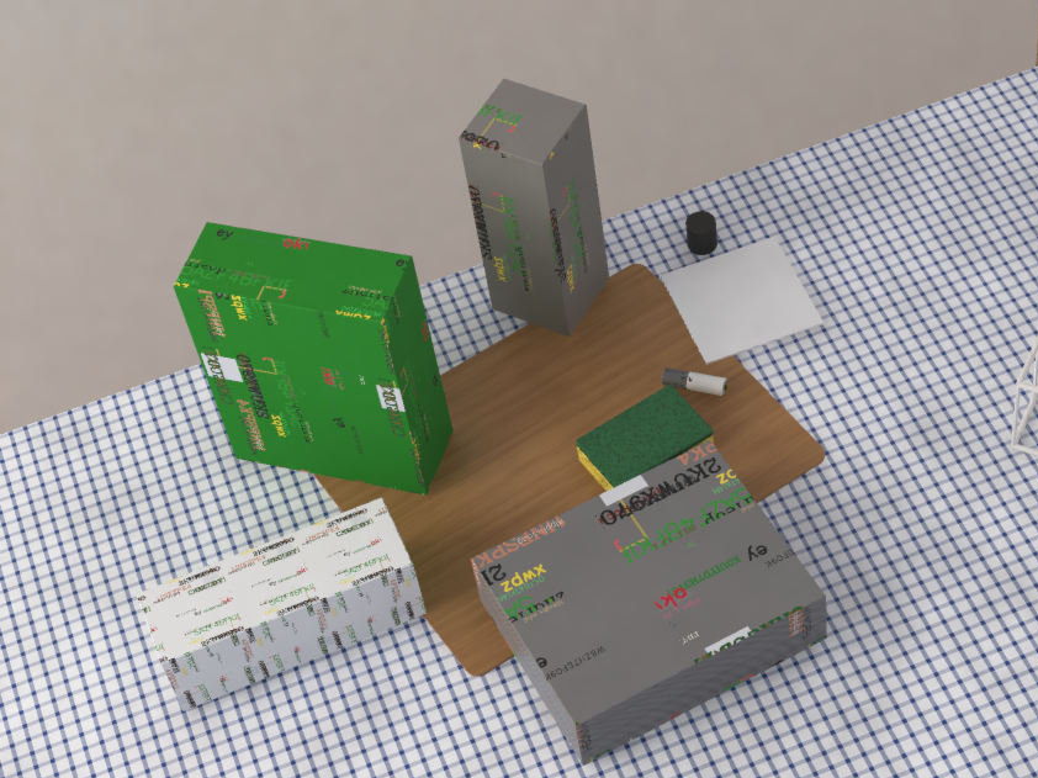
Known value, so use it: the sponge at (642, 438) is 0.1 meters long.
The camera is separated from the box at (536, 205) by 1.8 meters.
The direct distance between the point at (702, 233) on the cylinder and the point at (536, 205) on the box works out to 0.2 meters.
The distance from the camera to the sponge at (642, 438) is 1.9 meters.
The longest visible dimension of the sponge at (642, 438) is 0.1 meters.
